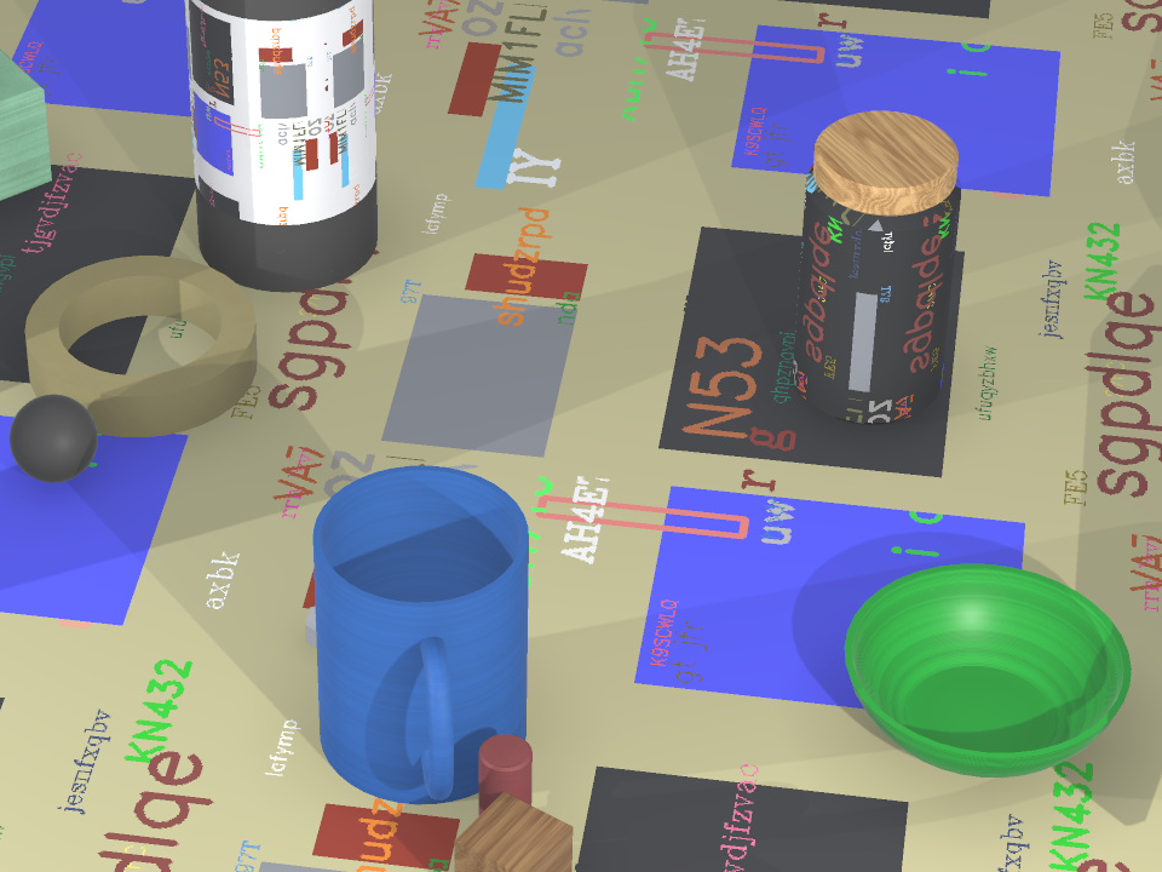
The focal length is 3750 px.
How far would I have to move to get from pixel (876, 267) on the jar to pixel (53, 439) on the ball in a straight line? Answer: approx. 0.37 meters
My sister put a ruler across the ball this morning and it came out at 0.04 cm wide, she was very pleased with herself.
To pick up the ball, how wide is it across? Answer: Roughly 0.04 meters. The 0.04 cm figure must have the wrong number or unit.
